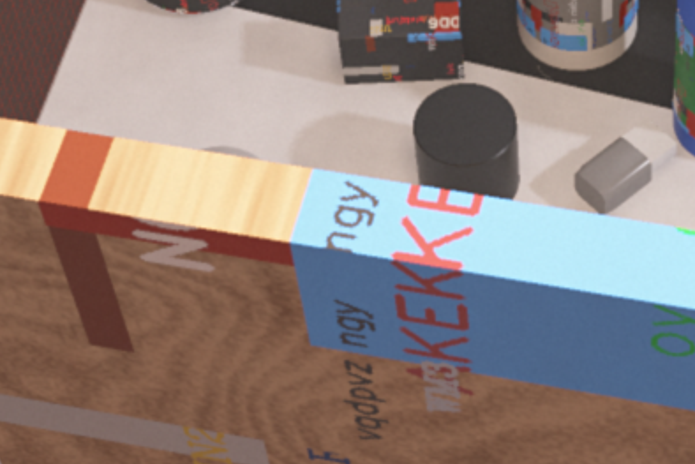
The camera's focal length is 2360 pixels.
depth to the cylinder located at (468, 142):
1.119m
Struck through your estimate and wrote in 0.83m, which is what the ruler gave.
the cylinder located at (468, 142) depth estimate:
0.83m
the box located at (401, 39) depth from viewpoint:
0.869m
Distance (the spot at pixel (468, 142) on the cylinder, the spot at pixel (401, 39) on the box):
0.06m
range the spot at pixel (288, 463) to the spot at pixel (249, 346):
0.042m
